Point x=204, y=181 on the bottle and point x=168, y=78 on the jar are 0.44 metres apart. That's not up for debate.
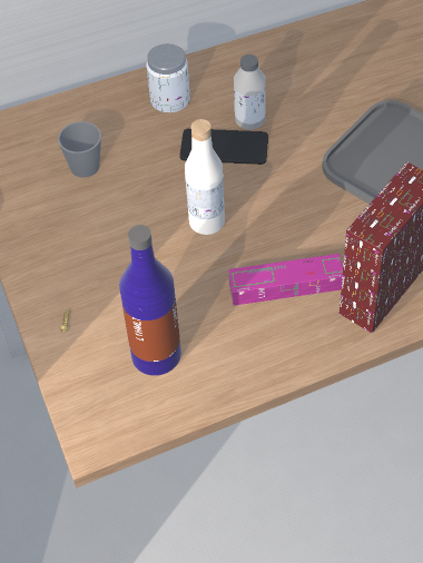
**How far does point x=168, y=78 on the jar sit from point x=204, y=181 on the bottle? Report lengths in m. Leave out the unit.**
0.44

